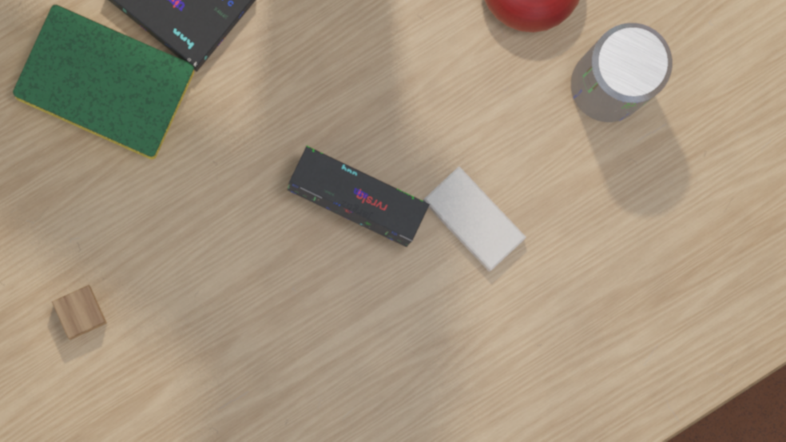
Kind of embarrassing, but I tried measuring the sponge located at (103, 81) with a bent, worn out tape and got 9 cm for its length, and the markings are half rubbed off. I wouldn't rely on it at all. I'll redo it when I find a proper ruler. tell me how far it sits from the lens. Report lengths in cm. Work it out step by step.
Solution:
Actual span ≈ 10.9 cm
Edges: (31, 49), (175, 113)
Apparent span = sqrt((175 - 31)^2 + (113 - 49)^2) = 158 px
Focal length ≈ 2970 px
Distance = focal length * actual span / apparent span = 2970 * 10.9 / 158 = 204.9 cm
